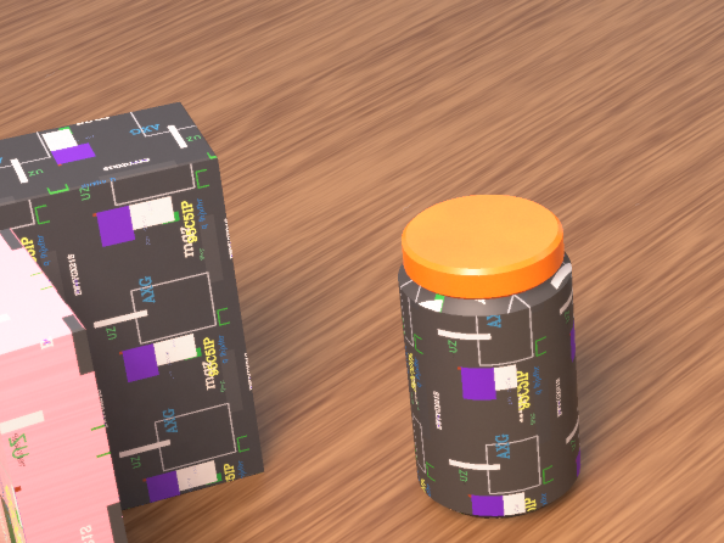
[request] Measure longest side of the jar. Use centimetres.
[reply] 14.4 centimetres
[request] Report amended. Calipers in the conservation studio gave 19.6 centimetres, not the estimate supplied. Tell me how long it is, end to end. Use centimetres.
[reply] 19.6 centimetres
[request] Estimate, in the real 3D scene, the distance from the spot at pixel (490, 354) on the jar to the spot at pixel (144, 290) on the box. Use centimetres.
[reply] 21.1 centimetres
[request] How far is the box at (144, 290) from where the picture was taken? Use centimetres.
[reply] 126.2 centimetres
